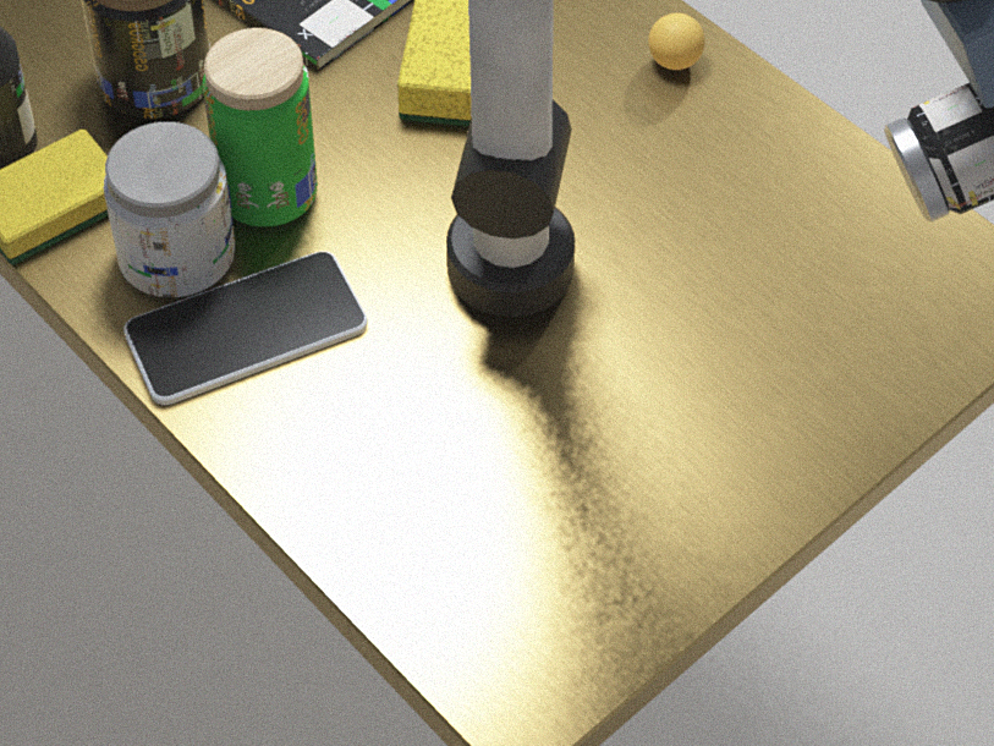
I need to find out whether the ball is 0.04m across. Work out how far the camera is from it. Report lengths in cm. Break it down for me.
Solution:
True size ≈ 4.2 cm
Edge pixels: (648, 41), (704, 41)
Apparent size = 704 - 648 = 56 px
Focal length ≈ 2120 px
Depth = focal length * true size / apparent size = 2120 * 4.2 / 56 = 159.0 cm
